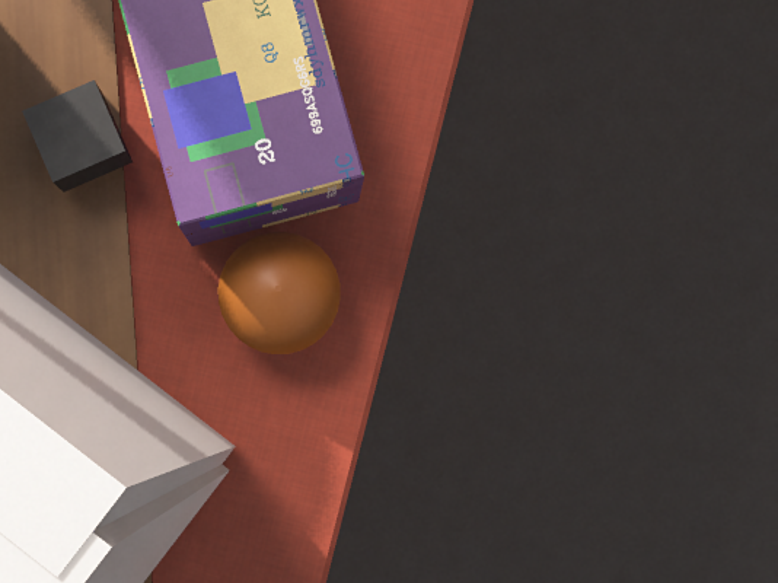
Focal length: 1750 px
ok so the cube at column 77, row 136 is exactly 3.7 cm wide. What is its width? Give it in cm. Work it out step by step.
Real span = 3.7 cm, as given
Answer: 3.7 cm
